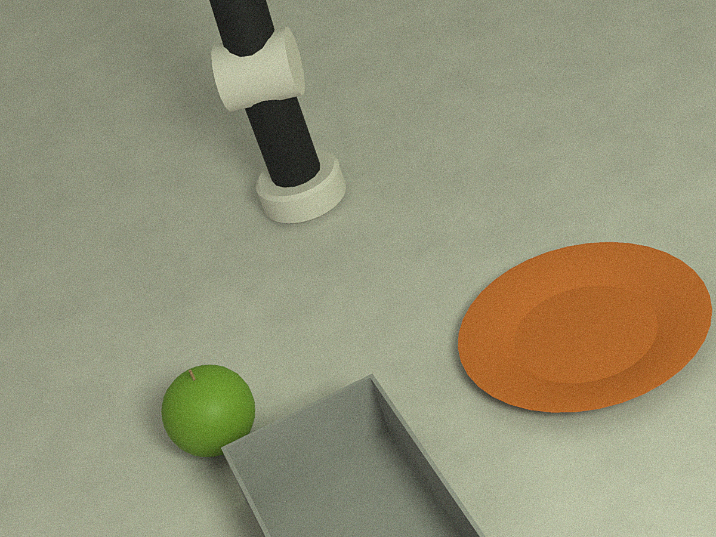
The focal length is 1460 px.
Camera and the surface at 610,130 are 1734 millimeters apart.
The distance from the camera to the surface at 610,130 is 1734 millimeters.
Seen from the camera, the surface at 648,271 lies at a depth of 1493 millimeters.
